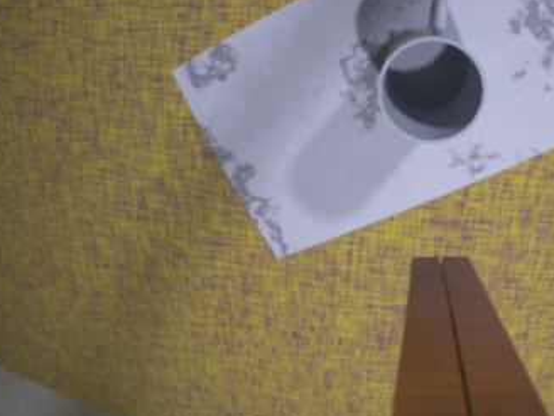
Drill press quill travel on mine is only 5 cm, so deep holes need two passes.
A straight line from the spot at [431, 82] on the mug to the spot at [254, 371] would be 45.4 cm long.
